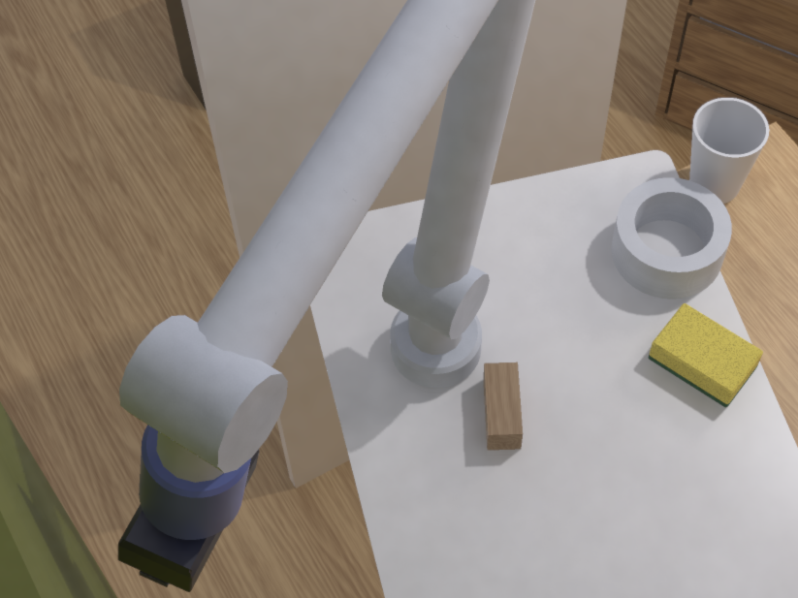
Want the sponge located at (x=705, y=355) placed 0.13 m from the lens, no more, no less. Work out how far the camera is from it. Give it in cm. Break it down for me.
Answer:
Physical size ~ 6.3 cm
Edge pixels: (686, 383), (722, 326)
Size in the image = sqrt((722 - 686)**2 + (383 - 326)**2) = 67 px
Focal length ~ 1370 px
Depth = focal length * physical size / size in the image = 1370 * 6.3 / 67 = 128.8 cm
